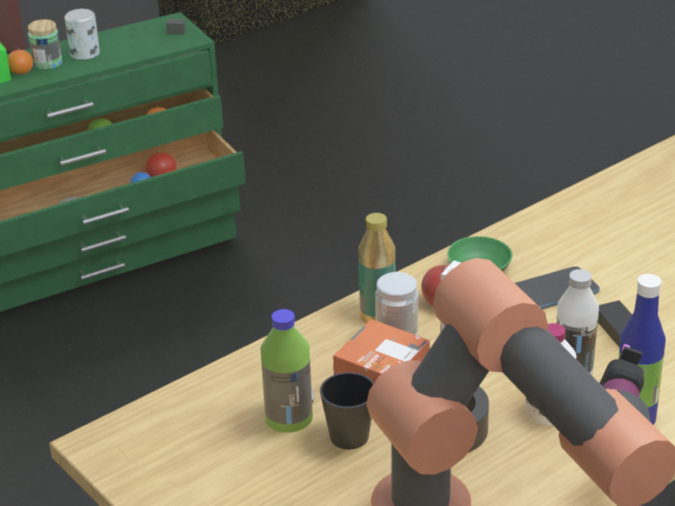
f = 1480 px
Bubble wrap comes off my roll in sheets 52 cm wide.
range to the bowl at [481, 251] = 238 cm
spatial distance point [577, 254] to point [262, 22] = 292 cm
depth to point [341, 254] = 395 cm
